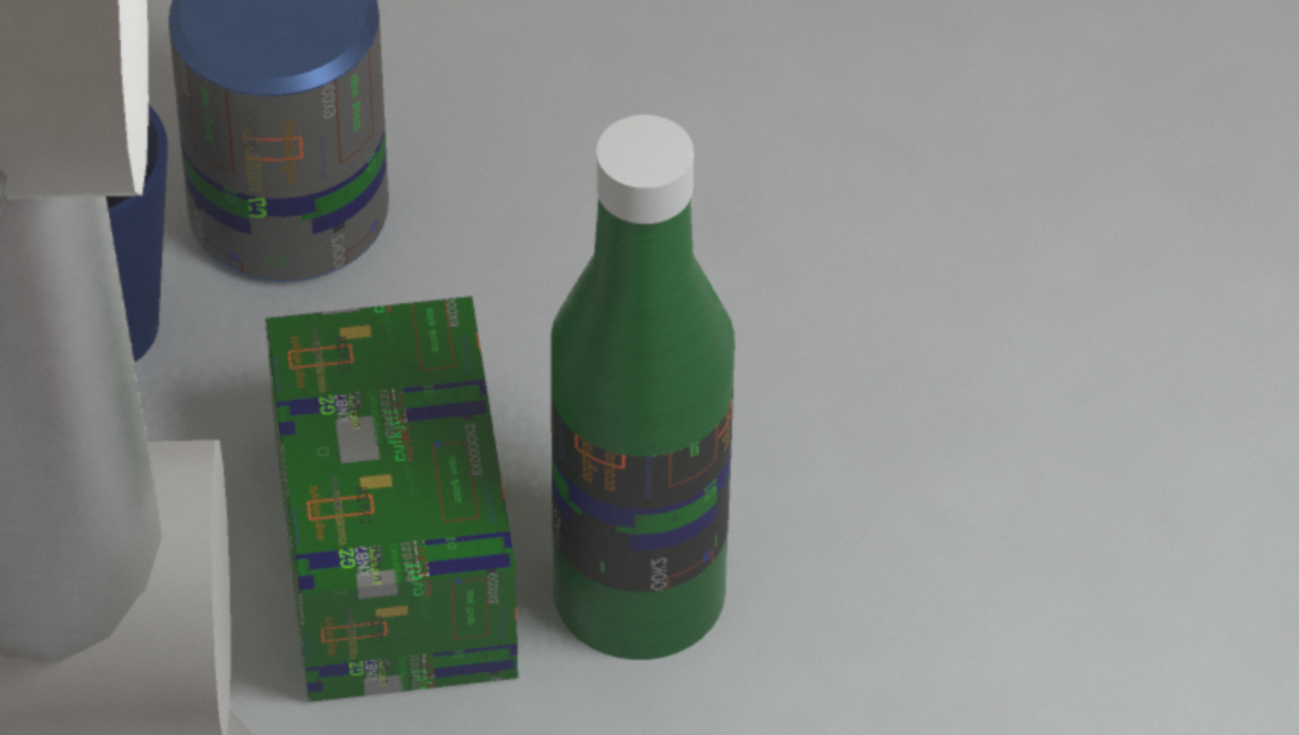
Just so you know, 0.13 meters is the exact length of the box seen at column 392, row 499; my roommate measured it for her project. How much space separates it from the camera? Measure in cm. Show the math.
Physical span = 13.0 cm (given)
Opposite edges: (371, 306), (418, 689)
Span in pixels = sqrt((418 - 371)^2 + (689 - 306)^2) = 386 px
Focal length: about 4770 px
Distance from the camera = focal length * physical span / span in pixels = 4770 * 13.0 / 386 = 160.6 cm
